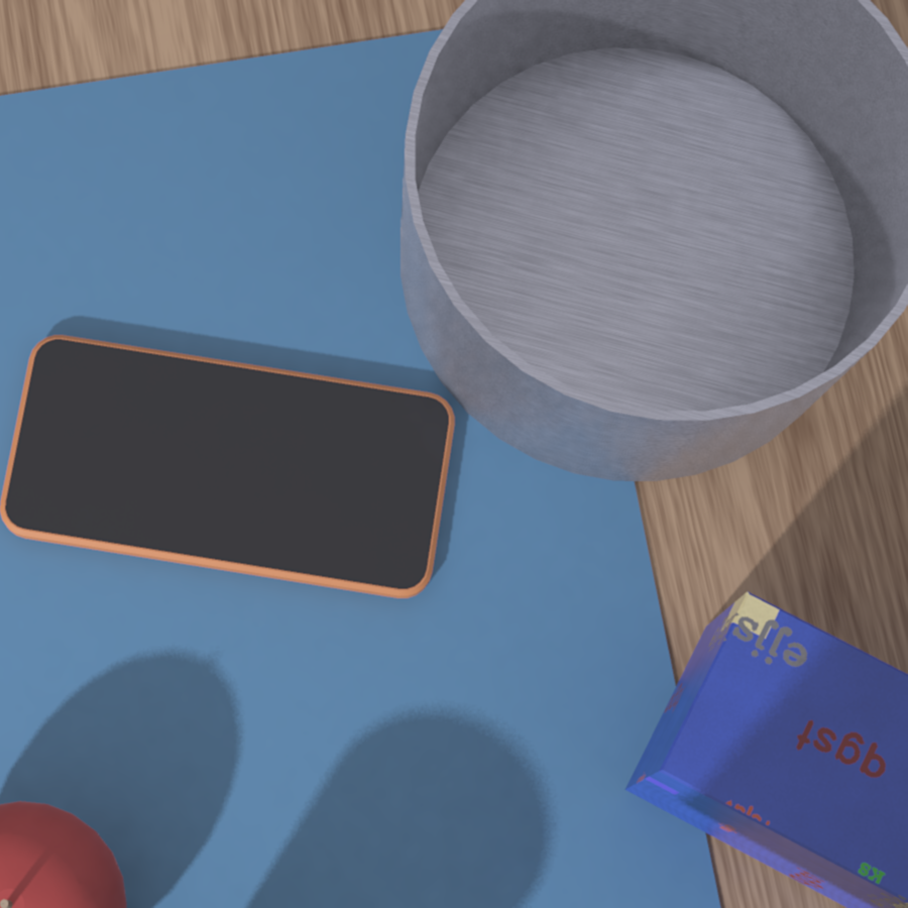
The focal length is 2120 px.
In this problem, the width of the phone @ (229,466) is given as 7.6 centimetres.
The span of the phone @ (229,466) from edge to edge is 7.6 centimetres.
